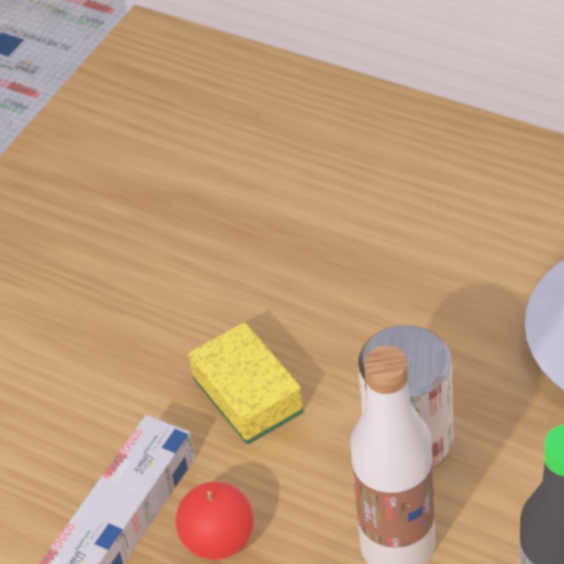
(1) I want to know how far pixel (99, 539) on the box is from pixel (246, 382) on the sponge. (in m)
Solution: 0.19 m
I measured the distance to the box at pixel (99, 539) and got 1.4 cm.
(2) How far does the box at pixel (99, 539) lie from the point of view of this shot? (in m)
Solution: It looks closer to 1.36 m, so I'd double-check that 1.4 cm.
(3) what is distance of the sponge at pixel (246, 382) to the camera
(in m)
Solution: 1.45 m
